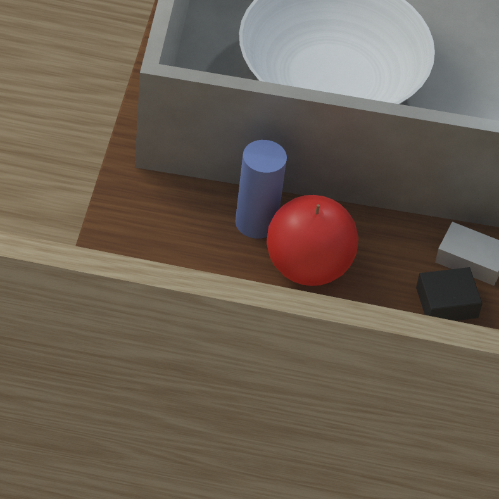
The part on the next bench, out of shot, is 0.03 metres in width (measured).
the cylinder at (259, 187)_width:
0.04 metres
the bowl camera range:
1.92 metres
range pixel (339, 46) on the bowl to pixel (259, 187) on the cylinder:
0.25 metres
